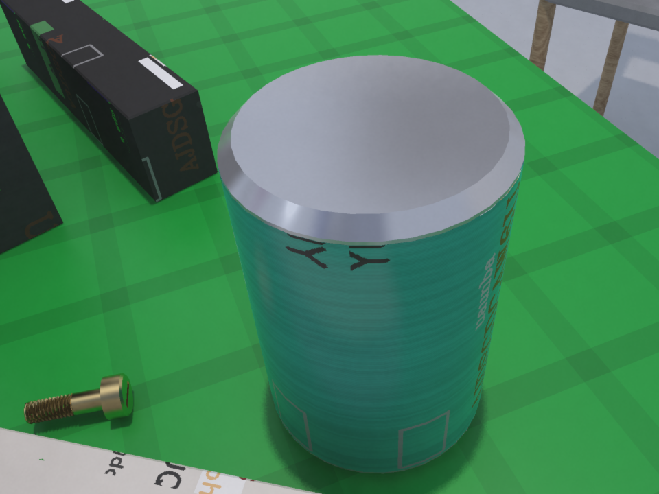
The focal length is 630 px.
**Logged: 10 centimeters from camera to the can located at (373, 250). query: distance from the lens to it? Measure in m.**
0.1 meters.

